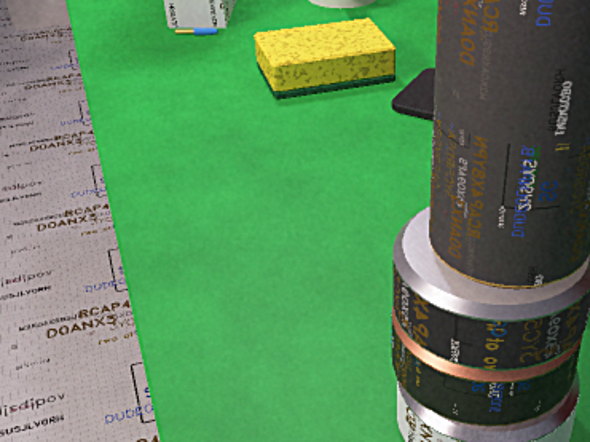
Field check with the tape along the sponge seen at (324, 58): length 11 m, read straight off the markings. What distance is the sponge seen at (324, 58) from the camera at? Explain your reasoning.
11 m can't be right, so I'll go by the picture.
True size ~ 11.3 cm
Endpoints: (259, 67), (395, 49)
Size in pixels = sqrt((395 - 259)**2 + (67 - 49)**2) = 137 px
Focal length ~ 830 px
Distance = focal length * true size / size in pixels = 830 * 11.3 / 137 = 68.5 cm
